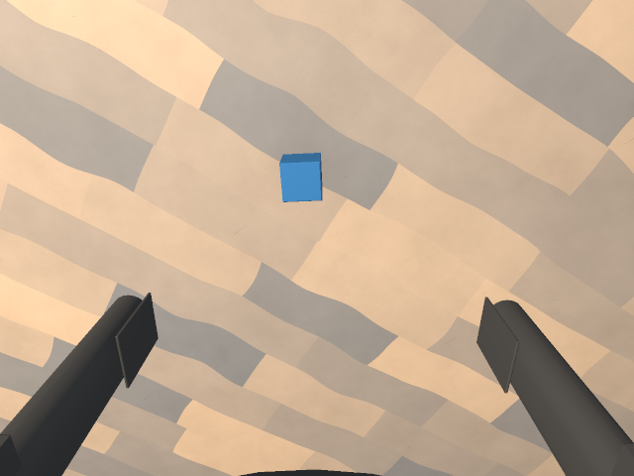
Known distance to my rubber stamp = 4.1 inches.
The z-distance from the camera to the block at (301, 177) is 11.9 inches.
